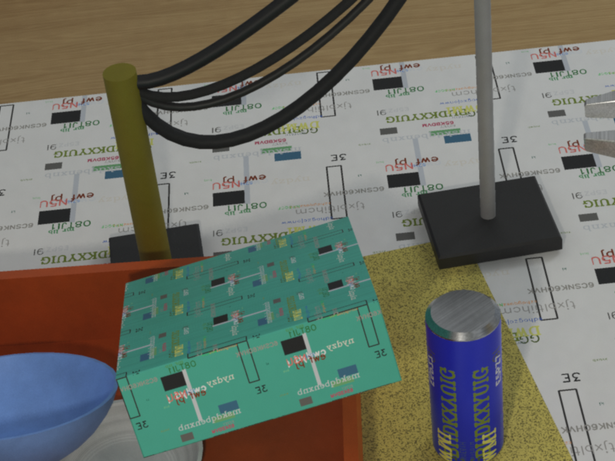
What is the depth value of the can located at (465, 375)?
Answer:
44.4 inches
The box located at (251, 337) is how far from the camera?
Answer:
41.1 inches
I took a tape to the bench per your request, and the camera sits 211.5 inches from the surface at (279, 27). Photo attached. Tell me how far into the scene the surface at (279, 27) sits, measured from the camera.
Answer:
211.5 inches
